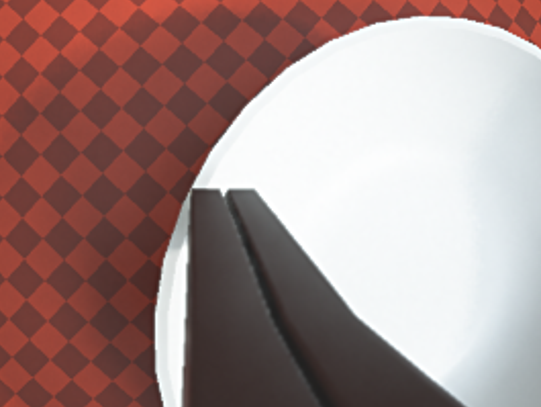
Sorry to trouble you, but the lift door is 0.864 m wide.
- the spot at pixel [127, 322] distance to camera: 0.143 m
